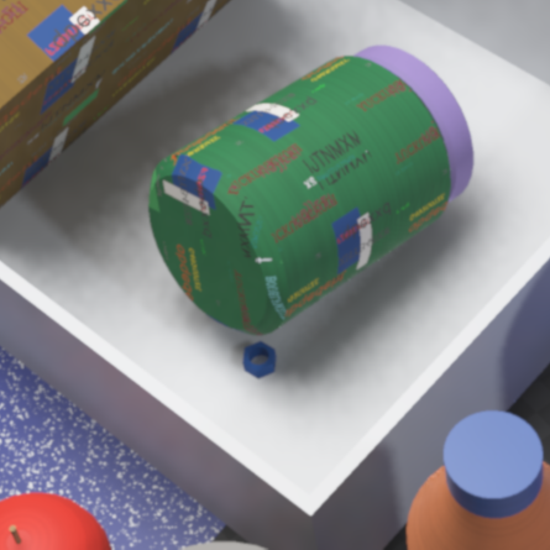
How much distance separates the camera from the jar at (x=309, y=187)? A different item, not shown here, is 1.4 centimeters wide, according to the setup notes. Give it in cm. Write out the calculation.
Physical size: about 7.9 cm
Opposite edges: (258, 103), (366, 266)
Size in the image = sqrt((366 - 258)^2 + (266 - 103)^2) = 196 px
Focal length: about 1970 px
Depth = focal length * physical size / size in the image = 1970 * 7.9 / 196 = 79.4 cm
